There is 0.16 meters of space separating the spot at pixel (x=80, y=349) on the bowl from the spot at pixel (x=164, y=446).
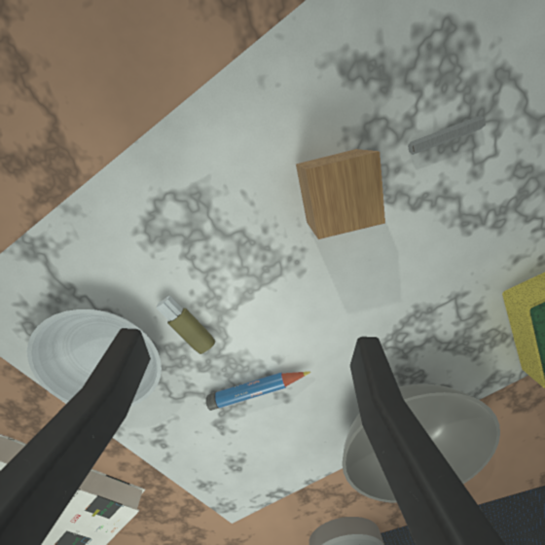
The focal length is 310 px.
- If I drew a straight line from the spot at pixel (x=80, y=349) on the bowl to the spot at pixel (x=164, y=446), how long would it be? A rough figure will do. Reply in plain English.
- The answer is 0.16 meters.
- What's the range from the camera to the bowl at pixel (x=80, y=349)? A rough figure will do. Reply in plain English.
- That's 0.3 meters.
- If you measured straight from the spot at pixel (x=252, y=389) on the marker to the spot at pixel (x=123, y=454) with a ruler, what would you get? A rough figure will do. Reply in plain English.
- I get 0.19 meters.
